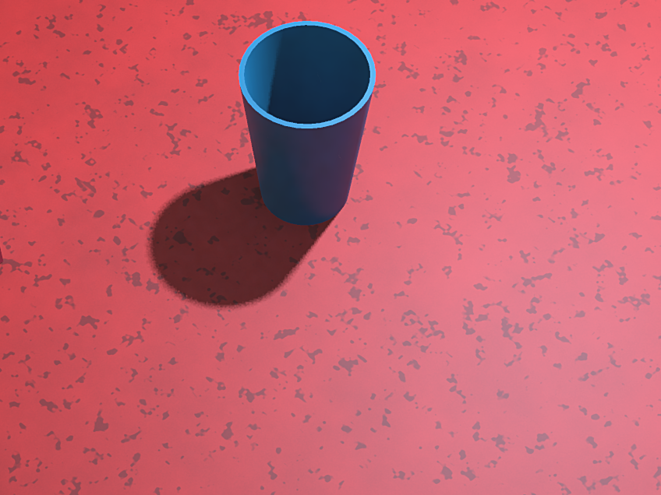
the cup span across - 7 cm
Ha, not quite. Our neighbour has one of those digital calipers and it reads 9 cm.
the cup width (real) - 9 cm
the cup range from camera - 147 cm
